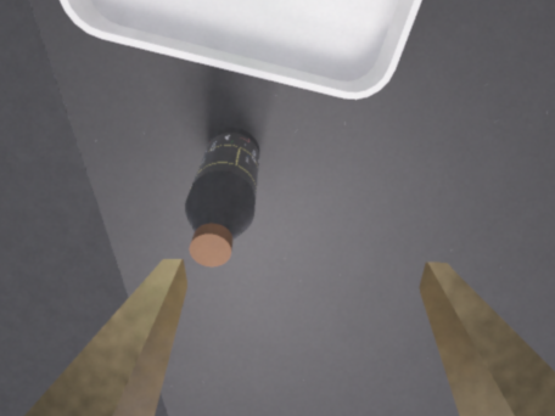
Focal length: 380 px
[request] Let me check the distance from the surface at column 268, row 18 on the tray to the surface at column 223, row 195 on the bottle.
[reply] That's roughly 177 mm.
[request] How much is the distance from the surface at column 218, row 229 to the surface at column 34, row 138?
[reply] It's about 1085 mm.
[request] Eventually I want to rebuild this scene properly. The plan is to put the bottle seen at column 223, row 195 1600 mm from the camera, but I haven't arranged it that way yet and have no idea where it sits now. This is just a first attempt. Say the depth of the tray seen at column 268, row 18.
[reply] The tray seen at column 268, row 18 sits about 342 mm away.
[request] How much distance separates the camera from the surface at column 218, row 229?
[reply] Somewhere near 275 mm.
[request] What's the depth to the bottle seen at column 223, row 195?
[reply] Somewhere near 298 mm.
